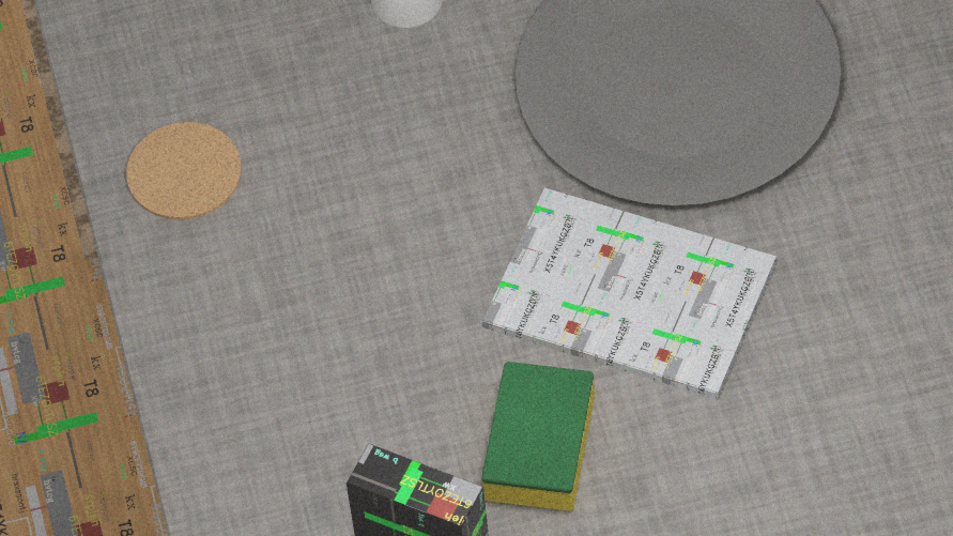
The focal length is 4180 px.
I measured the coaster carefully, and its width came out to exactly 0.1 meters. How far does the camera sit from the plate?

3.6 meters.

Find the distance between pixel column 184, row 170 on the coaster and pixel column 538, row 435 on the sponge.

I get 0.4 meters.

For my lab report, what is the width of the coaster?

It's 0.1 meters, as stated.

